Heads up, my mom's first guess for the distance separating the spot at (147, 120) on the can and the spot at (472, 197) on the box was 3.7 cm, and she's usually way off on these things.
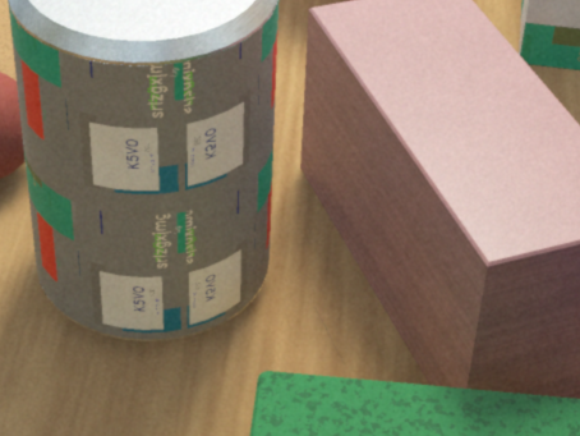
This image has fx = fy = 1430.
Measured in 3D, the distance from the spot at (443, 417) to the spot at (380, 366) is 5.6 cm.
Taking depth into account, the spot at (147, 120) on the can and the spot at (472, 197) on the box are 9 cm apart.
